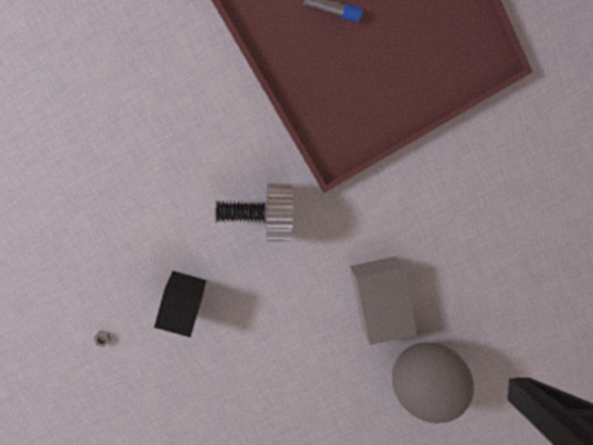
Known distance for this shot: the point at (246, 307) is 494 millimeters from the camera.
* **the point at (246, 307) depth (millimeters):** 494
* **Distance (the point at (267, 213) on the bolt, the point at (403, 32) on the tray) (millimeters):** 206
